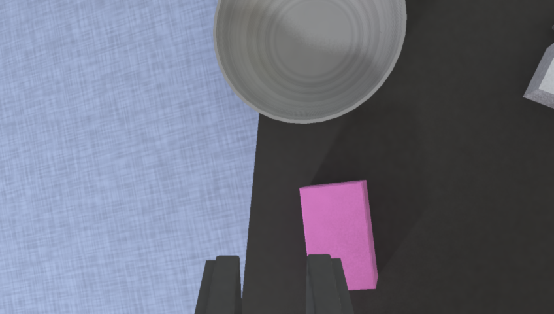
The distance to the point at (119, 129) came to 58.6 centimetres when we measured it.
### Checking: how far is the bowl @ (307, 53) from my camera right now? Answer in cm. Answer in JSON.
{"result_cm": 51.8}

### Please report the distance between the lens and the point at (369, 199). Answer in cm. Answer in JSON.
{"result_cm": 50.3}

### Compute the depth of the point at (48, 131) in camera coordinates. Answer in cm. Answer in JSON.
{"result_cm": 61.4}

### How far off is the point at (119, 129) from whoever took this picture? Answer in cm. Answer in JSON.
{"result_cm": 58.6}

